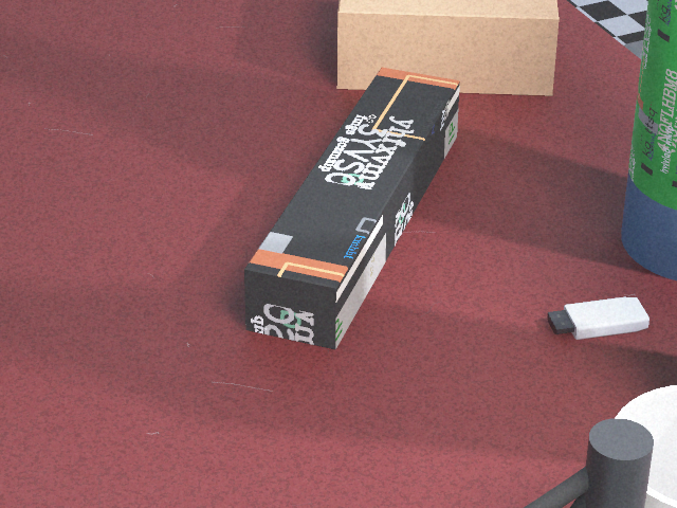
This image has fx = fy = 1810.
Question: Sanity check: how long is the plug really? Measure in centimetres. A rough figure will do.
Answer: 5cm

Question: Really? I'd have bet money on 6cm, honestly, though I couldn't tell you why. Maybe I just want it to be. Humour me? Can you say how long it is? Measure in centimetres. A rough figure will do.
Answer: 5cm

